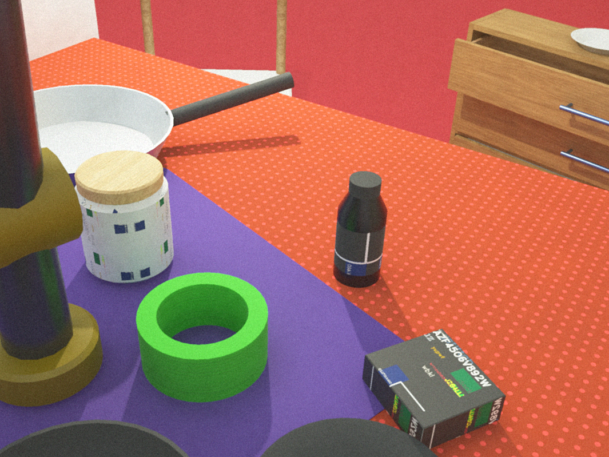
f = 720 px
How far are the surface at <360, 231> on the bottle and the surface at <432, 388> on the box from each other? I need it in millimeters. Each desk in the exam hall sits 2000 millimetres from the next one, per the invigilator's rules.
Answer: 170 millimetres.
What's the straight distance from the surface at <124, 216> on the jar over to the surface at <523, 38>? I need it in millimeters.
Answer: 1314 millimetres.
